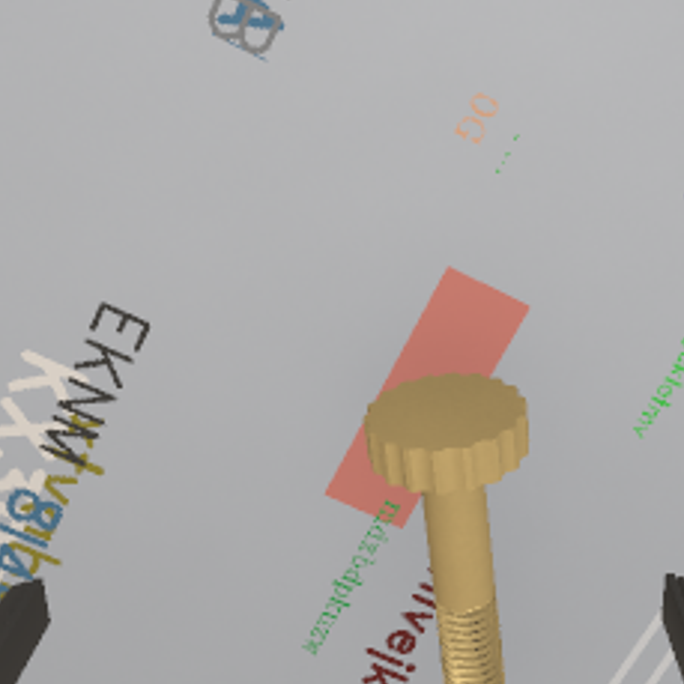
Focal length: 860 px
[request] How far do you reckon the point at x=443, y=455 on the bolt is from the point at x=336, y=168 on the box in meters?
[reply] That's roughly 0.04 meters.
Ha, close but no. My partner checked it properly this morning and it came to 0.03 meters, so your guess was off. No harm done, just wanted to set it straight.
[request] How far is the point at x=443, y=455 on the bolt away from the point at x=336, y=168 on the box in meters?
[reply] I get 0.03 meters.
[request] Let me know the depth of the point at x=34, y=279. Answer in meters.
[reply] The camera is 0.09 meters from the point at x=34, y=279.
